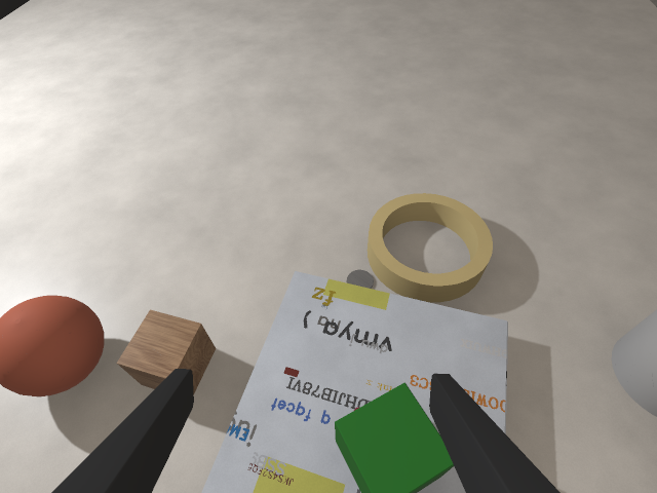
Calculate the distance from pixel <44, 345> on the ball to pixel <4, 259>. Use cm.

17.9 centimeters

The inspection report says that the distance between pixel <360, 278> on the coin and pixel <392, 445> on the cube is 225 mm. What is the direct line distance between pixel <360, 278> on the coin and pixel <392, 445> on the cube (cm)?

22.5 centimeters

